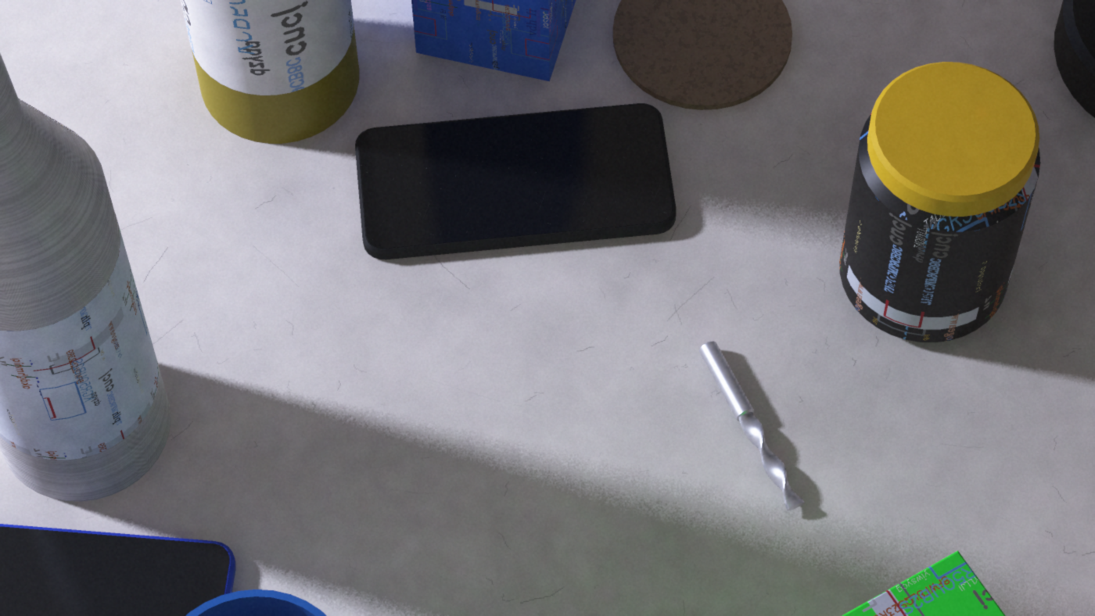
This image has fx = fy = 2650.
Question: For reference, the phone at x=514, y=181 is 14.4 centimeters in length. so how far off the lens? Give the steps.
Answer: Actual span = 14.4 cm (as stated)
Edges: (359, 195), (670, 166)
Span in the image = sqrt((670 - 359)^2 + (195 - 166)^2) = 312 px
Distance = focal length * actual span / span in the image = 2650 * 14.4 / 312 = 122.3 cm
